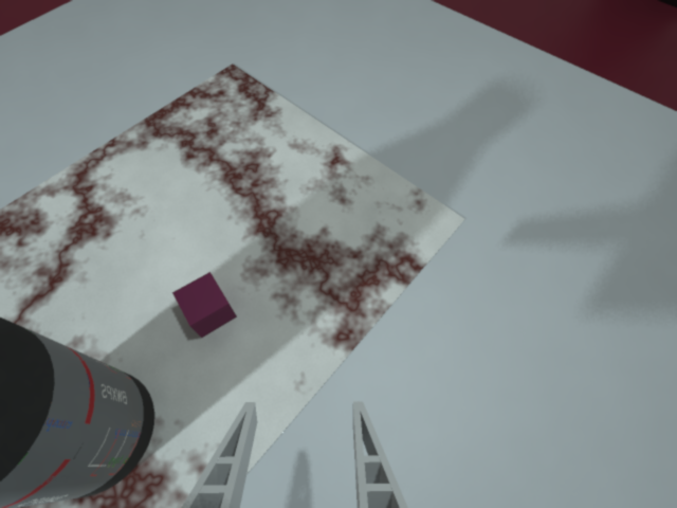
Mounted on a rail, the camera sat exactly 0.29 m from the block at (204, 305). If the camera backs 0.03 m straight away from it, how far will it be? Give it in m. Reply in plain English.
It works out to 0.32 m.
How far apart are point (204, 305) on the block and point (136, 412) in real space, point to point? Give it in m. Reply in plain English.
I get 0.081 m.
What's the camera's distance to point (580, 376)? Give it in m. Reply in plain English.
0.307 m from the camera.
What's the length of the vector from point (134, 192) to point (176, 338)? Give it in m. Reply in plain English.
Straight line: 0.157 m.
